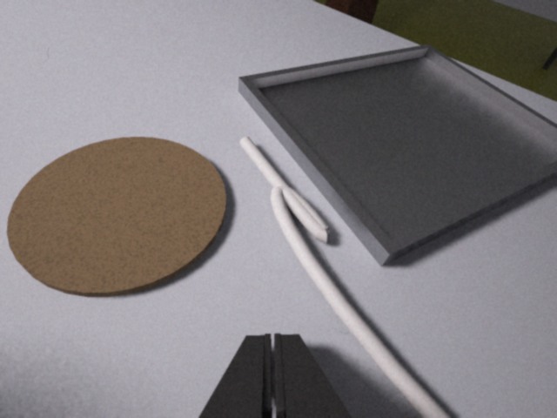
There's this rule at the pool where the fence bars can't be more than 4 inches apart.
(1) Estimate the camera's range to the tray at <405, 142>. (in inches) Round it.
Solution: It's roughly 8 inches from the lens.
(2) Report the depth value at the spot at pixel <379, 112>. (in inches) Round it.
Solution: That's 9 inches.
